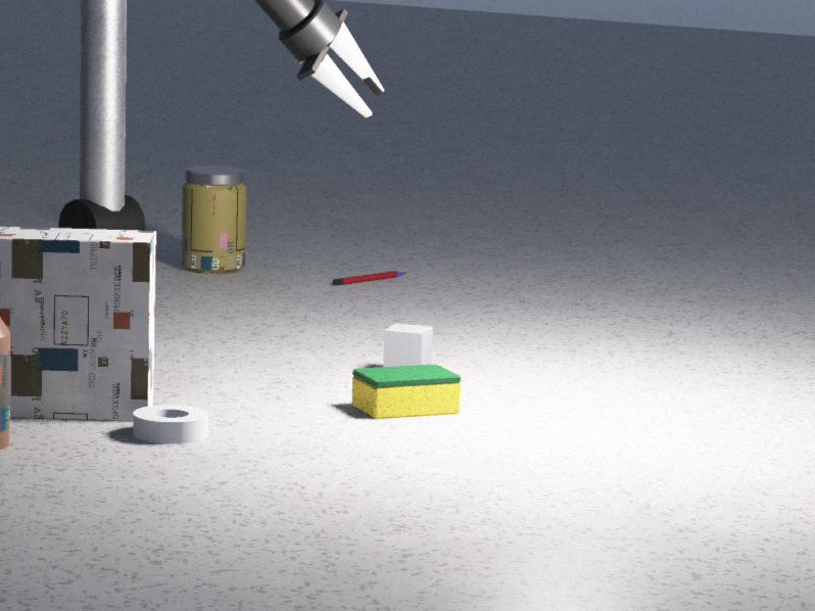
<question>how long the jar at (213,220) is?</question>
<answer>Probably 13 centimetres.</answer>
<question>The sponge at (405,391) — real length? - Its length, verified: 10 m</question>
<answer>Roughly 10 centimetres. The 10 m figure must have the wrong number or unit.</answer>
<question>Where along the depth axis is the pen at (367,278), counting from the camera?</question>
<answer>Close to 293 centimetres.</answer>
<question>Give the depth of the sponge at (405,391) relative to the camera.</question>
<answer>Estimated at 226 centimetres.</answer>
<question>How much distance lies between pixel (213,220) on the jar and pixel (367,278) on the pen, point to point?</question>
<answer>It's about 19 centimetres.</answer>
